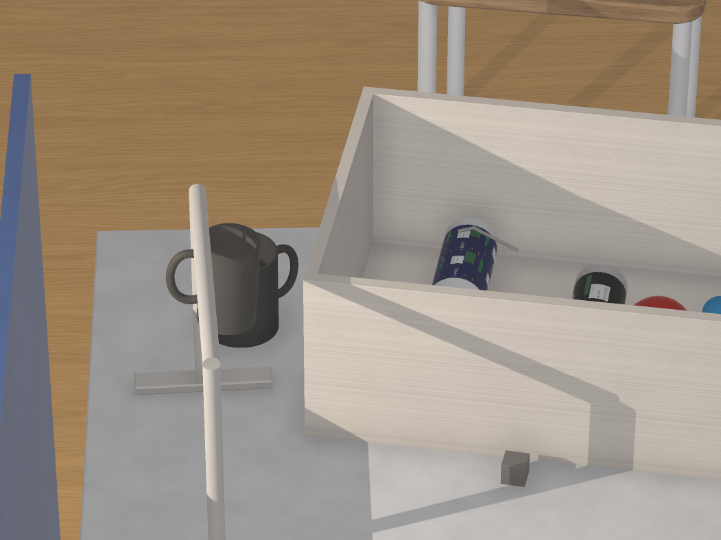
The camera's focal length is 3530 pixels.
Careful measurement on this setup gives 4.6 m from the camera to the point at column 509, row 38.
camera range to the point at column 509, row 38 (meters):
4.6
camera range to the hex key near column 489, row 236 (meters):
3.25
